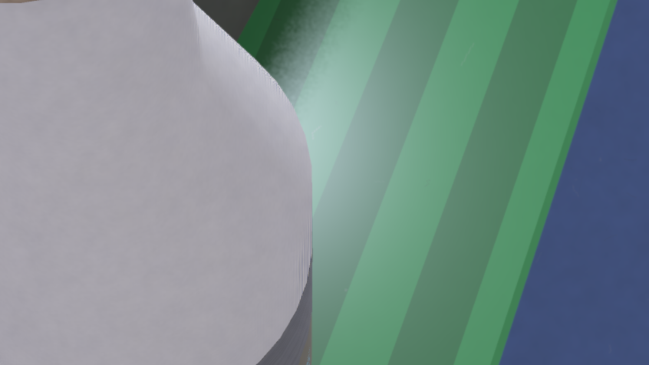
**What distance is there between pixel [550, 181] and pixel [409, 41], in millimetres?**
55

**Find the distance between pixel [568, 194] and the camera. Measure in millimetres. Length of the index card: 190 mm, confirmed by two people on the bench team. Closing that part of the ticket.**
1262

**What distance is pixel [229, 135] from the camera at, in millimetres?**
184

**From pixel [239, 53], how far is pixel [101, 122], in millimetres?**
40

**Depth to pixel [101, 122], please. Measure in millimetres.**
162

